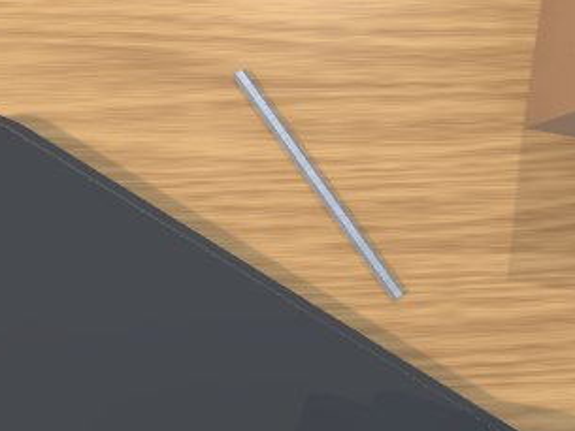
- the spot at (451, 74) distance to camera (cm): 14.6
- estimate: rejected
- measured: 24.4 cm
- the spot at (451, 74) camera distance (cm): 24.4
